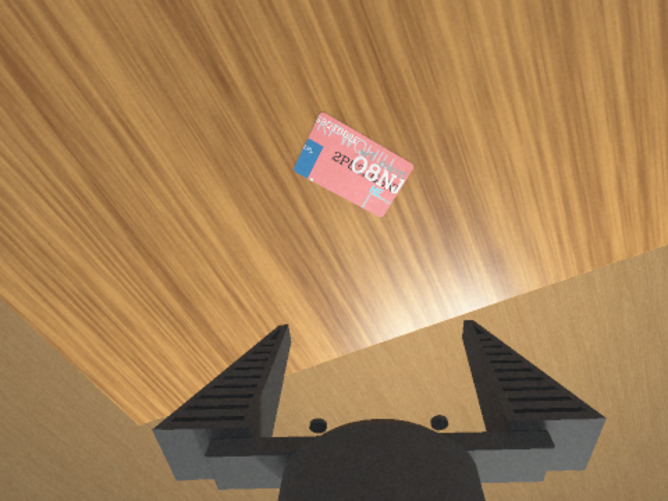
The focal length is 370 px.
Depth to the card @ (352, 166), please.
Depth: 12.2 inches.
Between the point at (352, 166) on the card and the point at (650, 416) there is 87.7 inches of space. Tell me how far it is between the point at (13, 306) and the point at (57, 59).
It comes to 10 inches.
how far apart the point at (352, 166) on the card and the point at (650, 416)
I get 87.7 inches.
